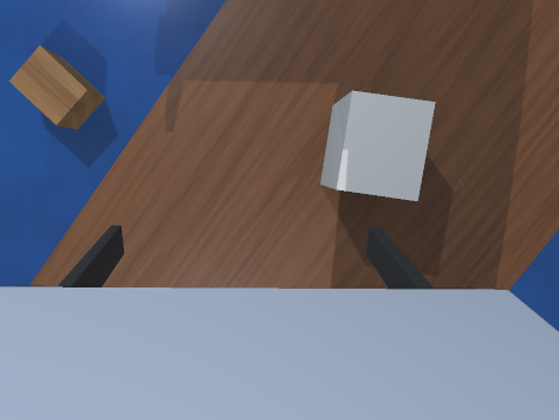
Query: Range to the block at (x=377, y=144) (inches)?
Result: Somewhere near 6.9 inches.
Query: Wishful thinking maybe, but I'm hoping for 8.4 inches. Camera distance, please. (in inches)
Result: Somewhere near 6.9 inches.
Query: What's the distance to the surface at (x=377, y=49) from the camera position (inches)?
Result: Its depth is about 8.4 inches.
